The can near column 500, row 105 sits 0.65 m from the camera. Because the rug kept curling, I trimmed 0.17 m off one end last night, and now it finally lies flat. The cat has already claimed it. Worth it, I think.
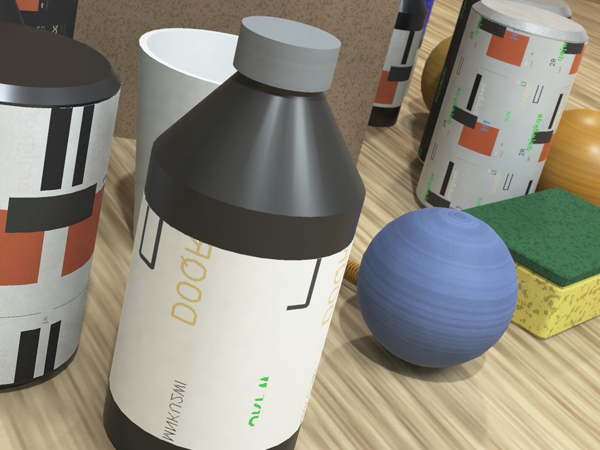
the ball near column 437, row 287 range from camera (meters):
0.465
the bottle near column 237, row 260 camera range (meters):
0.346
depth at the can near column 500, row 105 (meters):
0.65
